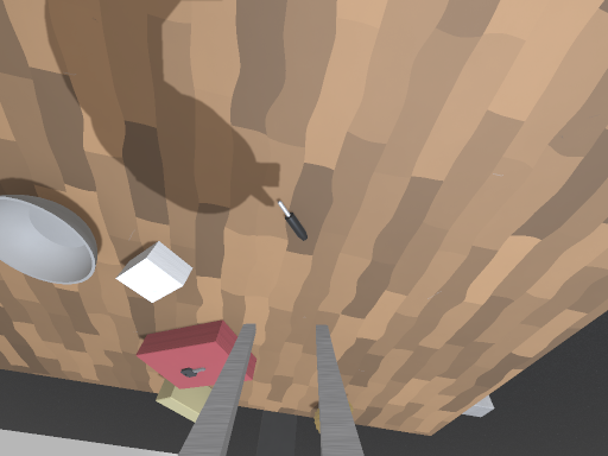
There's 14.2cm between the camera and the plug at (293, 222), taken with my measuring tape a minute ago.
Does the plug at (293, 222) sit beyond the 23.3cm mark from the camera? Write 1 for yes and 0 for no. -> 0
